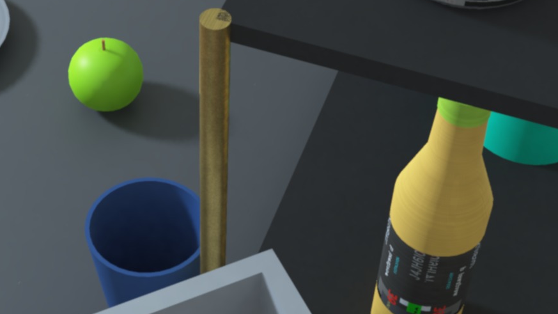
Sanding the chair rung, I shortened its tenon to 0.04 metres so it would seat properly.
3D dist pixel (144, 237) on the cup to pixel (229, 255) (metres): 0.08
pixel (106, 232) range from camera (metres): 0.78
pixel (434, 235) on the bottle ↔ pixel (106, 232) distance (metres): 0.22
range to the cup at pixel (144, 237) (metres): 0.81
